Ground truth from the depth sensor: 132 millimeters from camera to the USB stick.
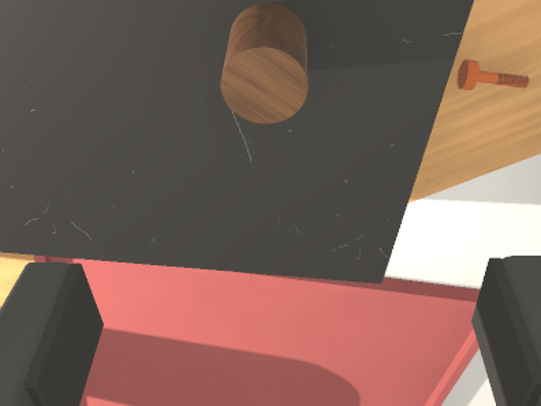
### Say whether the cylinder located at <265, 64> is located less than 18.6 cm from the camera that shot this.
yes

